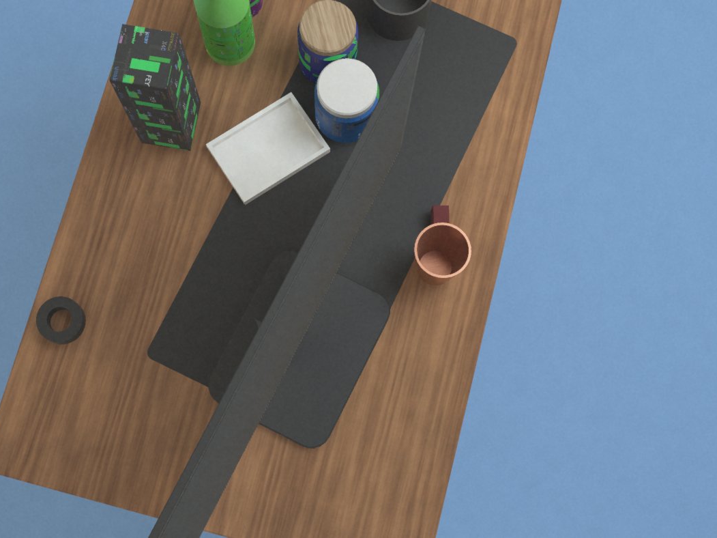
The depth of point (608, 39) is 2292 mm.
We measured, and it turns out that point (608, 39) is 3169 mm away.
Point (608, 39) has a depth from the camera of 3169 mm.
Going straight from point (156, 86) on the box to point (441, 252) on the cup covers 597 mm.
